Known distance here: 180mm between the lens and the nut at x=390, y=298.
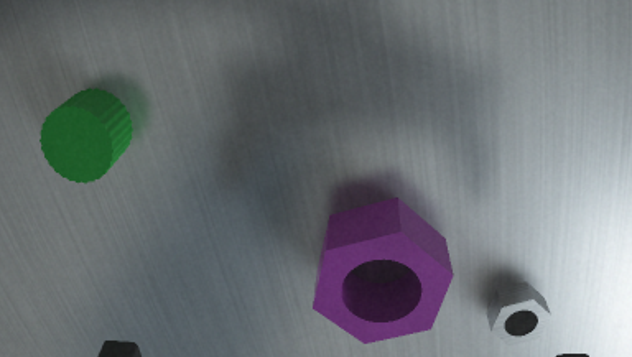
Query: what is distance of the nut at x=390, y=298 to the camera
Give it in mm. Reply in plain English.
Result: The depth is 180mm.
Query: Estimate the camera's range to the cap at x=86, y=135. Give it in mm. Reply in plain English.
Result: 153mm.
